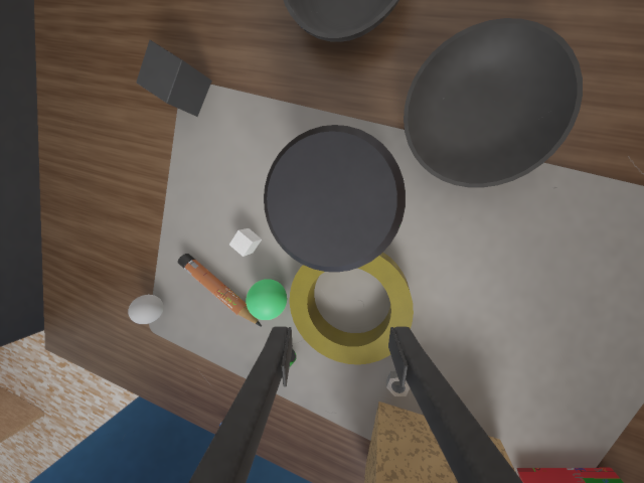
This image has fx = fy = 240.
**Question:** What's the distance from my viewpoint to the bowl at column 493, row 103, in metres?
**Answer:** 0.18

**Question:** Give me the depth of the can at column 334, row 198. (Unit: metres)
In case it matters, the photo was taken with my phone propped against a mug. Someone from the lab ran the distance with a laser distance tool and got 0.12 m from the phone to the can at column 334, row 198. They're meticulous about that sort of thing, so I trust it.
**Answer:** 0.12

